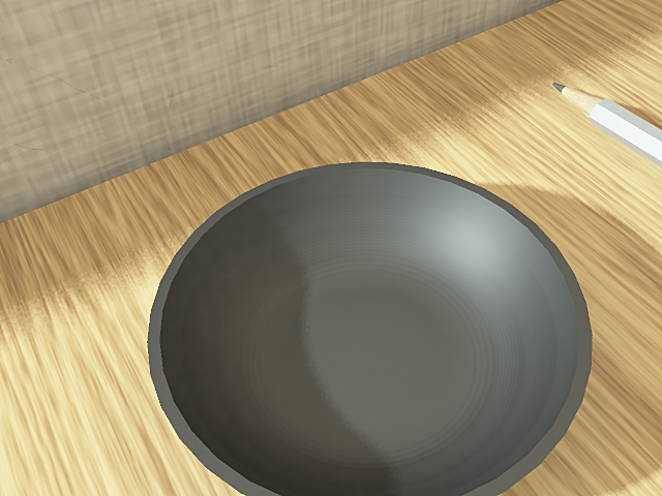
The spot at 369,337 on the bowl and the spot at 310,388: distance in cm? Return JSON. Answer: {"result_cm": 2.2}
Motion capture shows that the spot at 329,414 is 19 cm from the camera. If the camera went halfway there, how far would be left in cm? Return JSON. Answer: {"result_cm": 9.5}
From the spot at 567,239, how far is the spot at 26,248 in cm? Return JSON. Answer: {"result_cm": 18.7}
